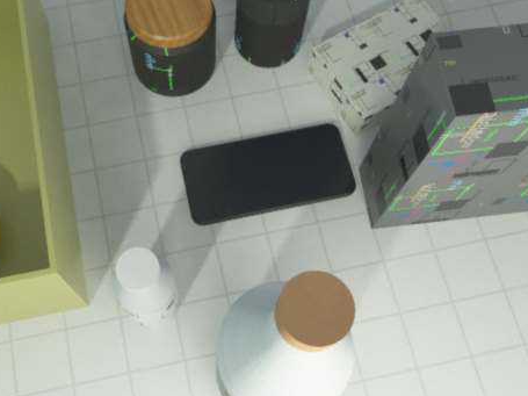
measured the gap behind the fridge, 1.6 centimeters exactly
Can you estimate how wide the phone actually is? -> 7.3 centimeters
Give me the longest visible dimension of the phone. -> 15.1 centimeters
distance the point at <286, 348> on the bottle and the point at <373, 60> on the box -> 39 centimeters
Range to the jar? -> 53.5 centimeters
